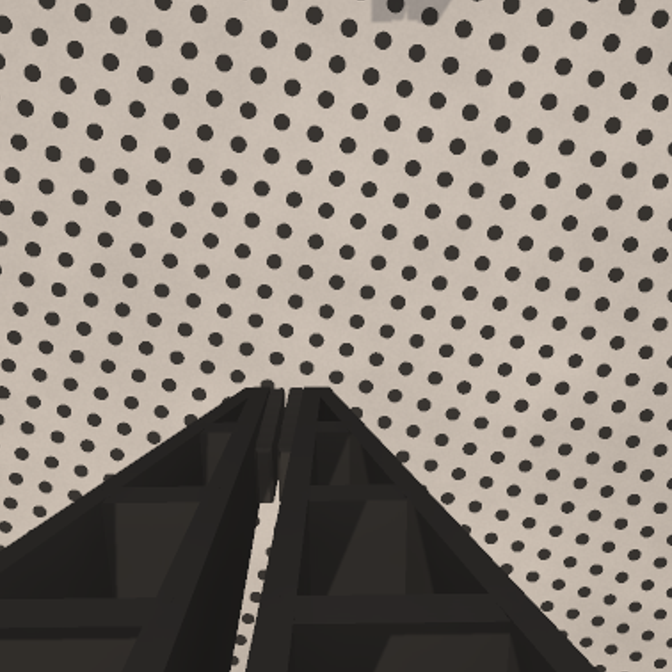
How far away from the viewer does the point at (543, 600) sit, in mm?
188 mm
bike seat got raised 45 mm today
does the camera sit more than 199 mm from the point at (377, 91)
No
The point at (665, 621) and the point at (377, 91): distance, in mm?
174 mm
